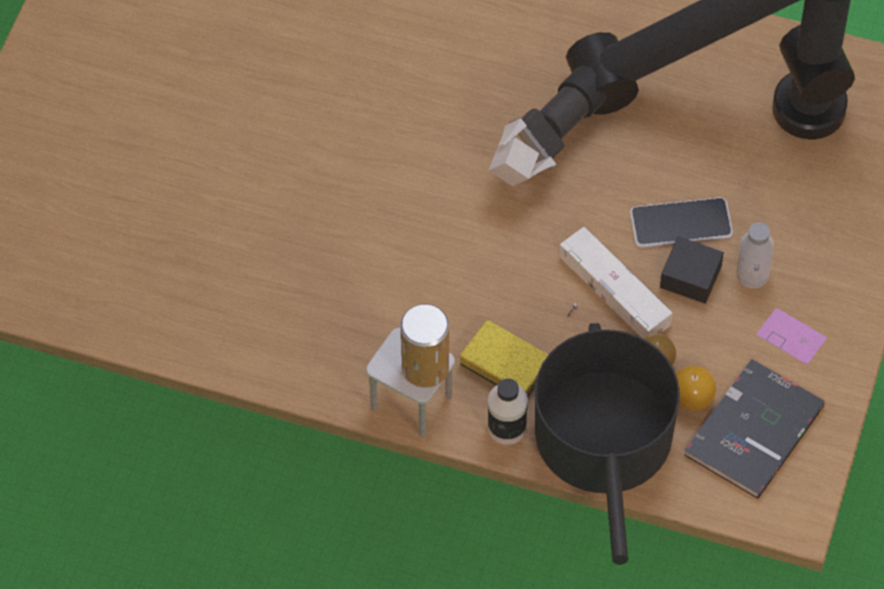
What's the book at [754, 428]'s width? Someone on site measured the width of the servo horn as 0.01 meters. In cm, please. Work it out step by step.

Depth: about 439.3 cm
Endpoints: (720, 403), (789, 453)
Size in the image = sqrt((789 - 720)^2 + (453 - 403)^2) = 85 px
Focal length: about 3140 px
Real size = depth * size in the image / focal length = 439.3 * 85 / 3140 = 11.9 cm
